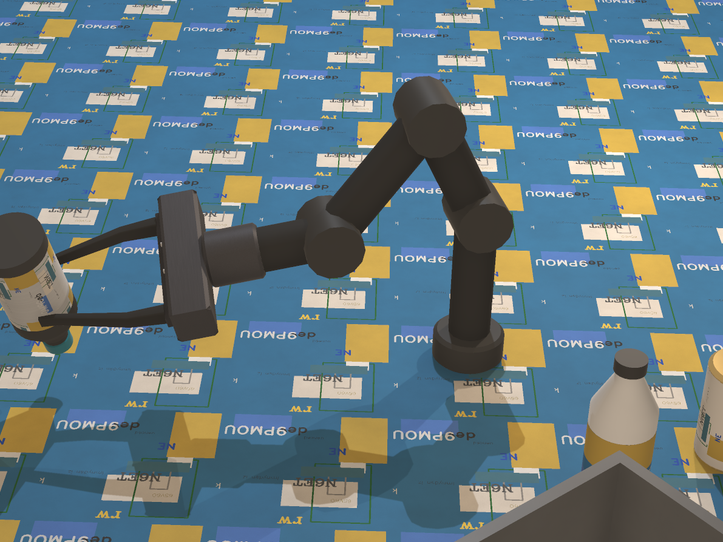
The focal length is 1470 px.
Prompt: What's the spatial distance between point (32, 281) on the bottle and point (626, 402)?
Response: About 0.57 meters.

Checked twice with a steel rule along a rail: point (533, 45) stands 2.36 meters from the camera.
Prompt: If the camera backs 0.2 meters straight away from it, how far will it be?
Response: 2.56 meters.

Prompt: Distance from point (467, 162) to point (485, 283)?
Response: About 0.15 meters.

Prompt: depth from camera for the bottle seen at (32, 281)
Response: About 1.41 meters.

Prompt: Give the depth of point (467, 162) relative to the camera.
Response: About 1.48 meters.

